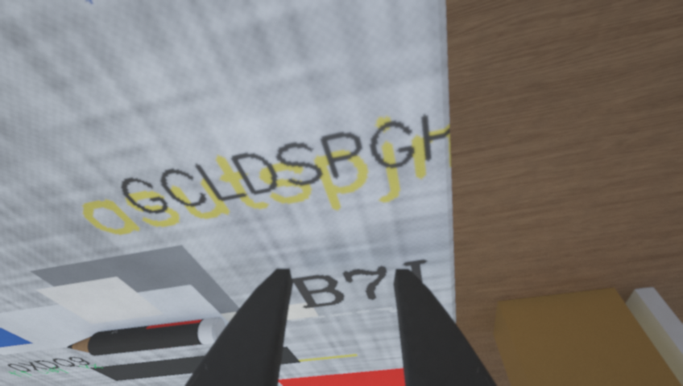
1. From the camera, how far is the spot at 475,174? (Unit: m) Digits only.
1.019
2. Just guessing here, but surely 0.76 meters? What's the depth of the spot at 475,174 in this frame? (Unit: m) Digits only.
1.019
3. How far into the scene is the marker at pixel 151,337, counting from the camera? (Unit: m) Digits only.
0.162
